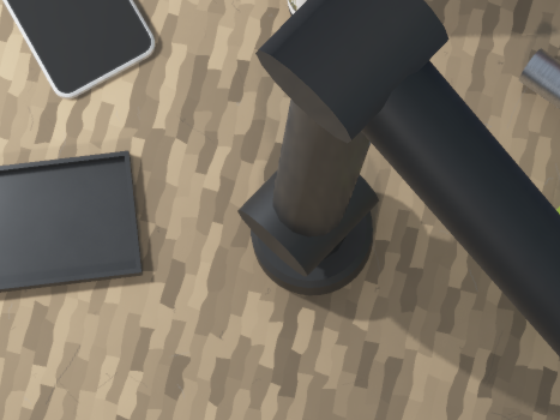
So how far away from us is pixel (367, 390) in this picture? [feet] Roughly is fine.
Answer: 6 ft
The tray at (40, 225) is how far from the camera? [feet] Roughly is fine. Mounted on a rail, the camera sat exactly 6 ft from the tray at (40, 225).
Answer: 6 ft
